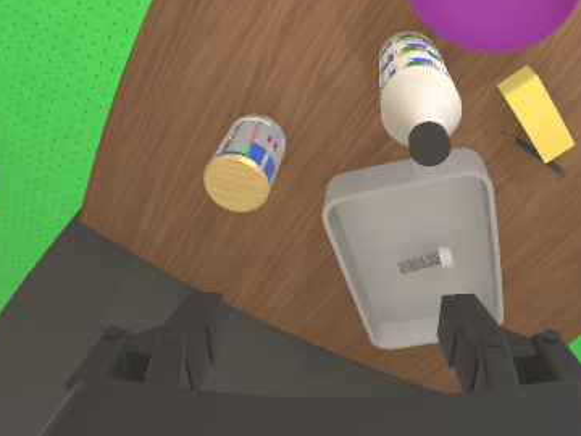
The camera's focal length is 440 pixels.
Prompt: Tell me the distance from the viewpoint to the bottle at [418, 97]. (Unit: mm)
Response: 315 millimetres

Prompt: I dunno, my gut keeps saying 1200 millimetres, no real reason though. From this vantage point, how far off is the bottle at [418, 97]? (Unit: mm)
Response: 315 millimetres

